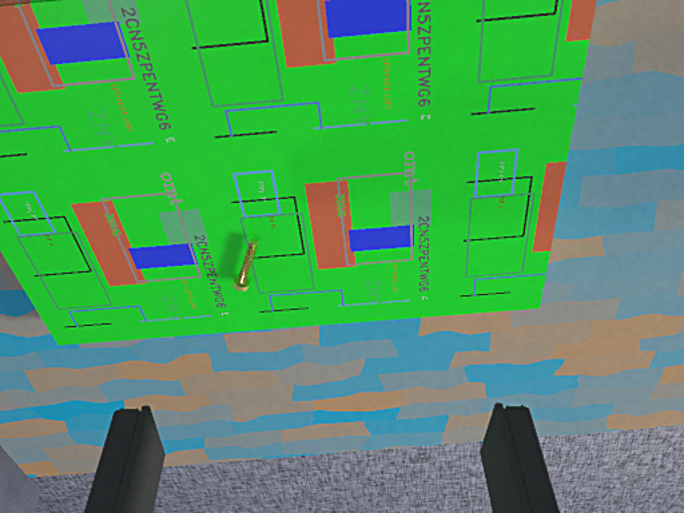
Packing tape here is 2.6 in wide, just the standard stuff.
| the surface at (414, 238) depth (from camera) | 8 in. |
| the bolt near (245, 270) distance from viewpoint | 8 in. |
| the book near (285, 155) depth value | 7 in. |
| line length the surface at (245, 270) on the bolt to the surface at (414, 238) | 2 in. |
